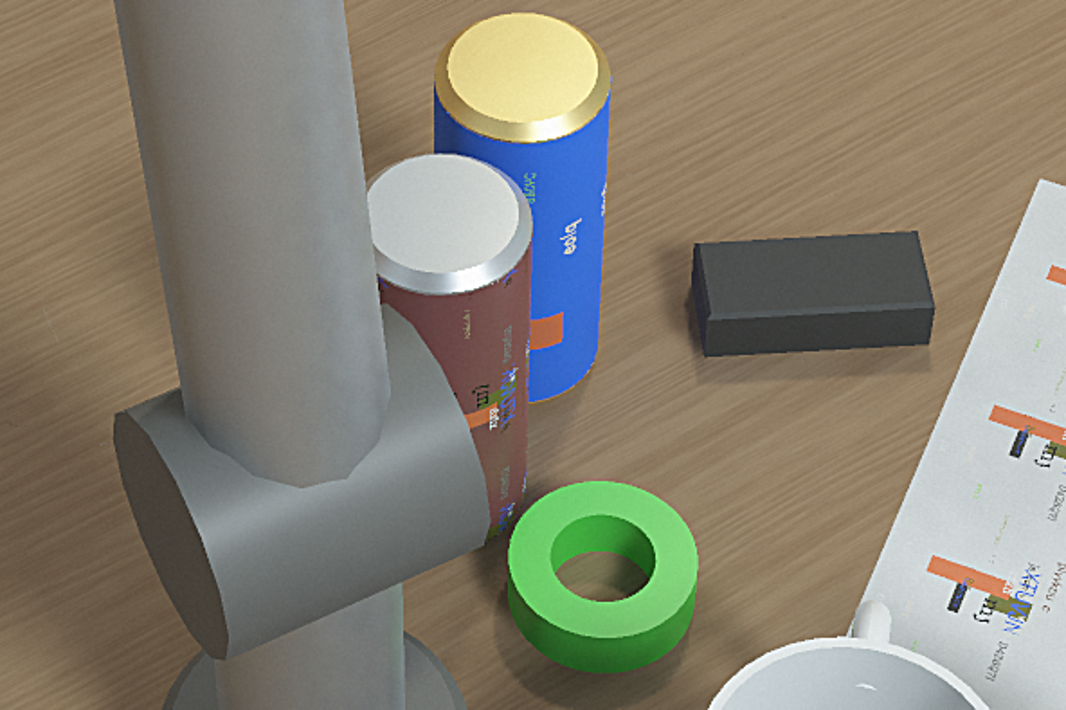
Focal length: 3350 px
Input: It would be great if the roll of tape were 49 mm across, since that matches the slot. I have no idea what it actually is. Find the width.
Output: Approximately 56 mm.
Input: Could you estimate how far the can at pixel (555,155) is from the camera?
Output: I'd estimate 993 mm.
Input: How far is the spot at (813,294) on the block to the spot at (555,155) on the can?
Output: About 135 mm apart.
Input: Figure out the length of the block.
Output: Approximately 76 mm.
